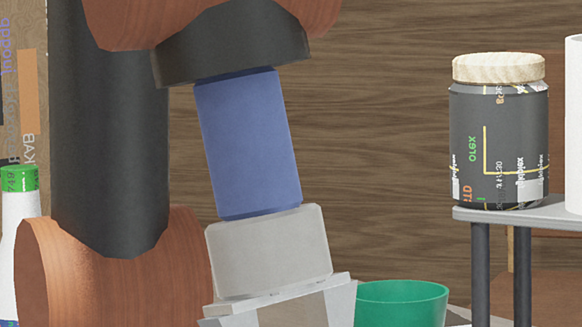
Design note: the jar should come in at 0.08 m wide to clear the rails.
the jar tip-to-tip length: 0.11 m
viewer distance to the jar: 1.38 m
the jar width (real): 0.06 m
